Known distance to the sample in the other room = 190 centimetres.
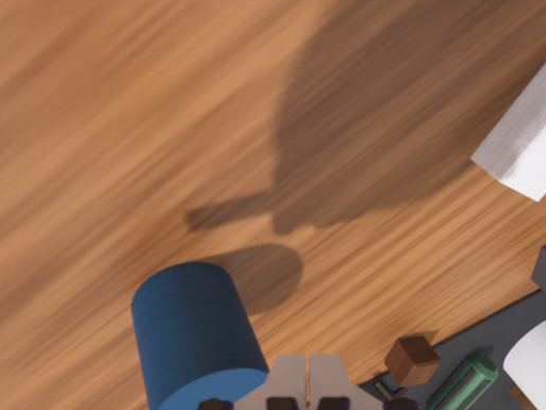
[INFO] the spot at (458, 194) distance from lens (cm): 19.4
